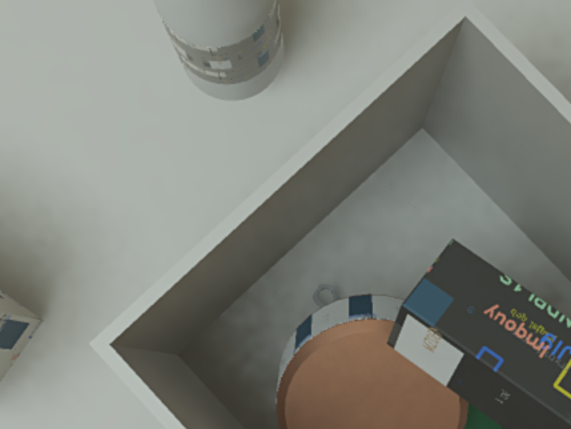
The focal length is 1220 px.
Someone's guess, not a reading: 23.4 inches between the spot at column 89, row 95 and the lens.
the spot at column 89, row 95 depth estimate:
27.8 inches
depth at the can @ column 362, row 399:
20.9 inches
